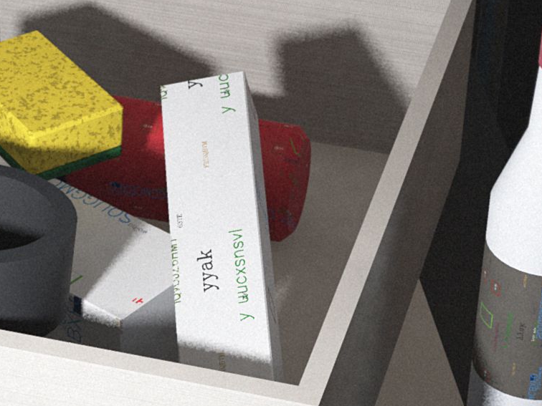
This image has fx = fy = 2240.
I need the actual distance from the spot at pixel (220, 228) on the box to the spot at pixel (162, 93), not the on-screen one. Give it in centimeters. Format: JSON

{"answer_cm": 9.6}

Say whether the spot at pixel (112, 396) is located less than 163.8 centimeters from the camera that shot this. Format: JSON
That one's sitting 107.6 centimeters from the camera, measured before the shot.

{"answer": true}

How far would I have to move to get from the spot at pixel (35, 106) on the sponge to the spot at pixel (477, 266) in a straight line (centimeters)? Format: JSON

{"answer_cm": 29.3}

